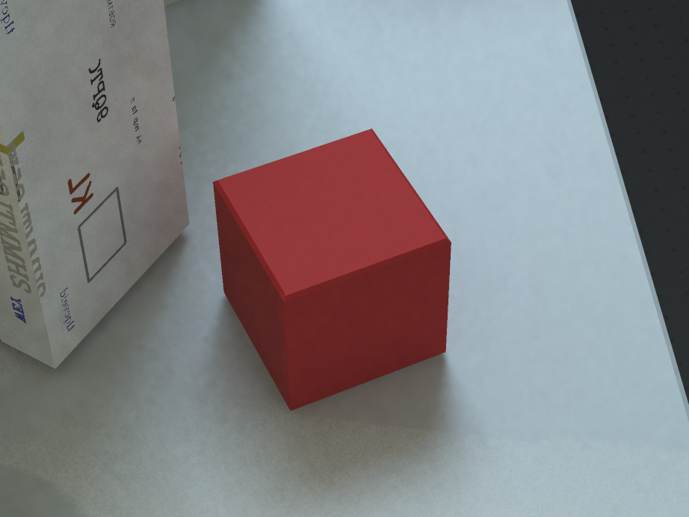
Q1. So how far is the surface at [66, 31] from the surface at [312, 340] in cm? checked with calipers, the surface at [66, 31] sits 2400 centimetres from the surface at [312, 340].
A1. About 10.2 centimetres, going by the photo. Is 2400 centimetres a typo?

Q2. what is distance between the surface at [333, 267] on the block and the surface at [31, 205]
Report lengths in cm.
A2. About 7.8 centimetres.

